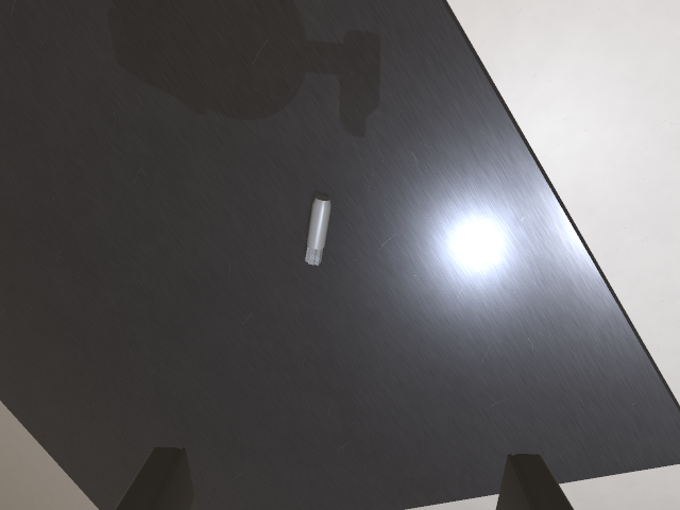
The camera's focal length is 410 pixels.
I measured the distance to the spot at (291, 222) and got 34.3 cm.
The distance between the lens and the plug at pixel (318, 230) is 32.2 cm.
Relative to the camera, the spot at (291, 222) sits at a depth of 34.3 cm.
